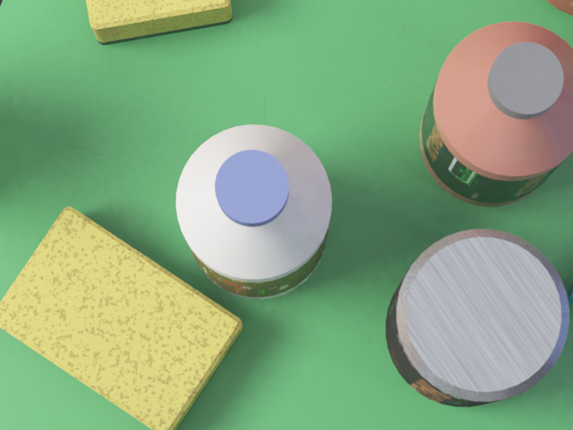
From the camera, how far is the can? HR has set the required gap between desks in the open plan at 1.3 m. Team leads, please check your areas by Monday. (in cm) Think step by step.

True span ~ 7.4 cm
Edge pixels: (404, 276), (553, 365)
Span in pixels = sqrt((553 - 404)**2 + (365 - 276)**2) = 174 px
Focal length ~ 2000 px
Depth = focal length * true span / span in pixels = 2000 * 7.4 / 174 = 85.1 cm
